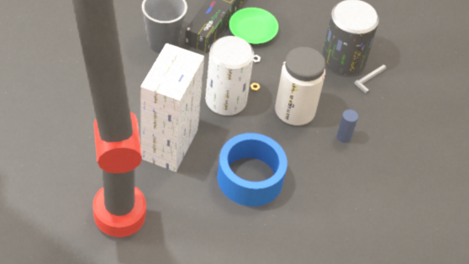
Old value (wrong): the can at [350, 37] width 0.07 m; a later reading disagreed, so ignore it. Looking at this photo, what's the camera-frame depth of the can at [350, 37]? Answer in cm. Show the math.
True size ≈ 7.0 cm
Edges: (327, 32), (371, 43)
Size in the image = √((371 − 327)² + (43 − 32)²) = 45 px
Focal length ≈ 900 px
Depth = focal length × true size ÷ size in the image = 900 × 7.0 ÷ 45 = 140.0 cm
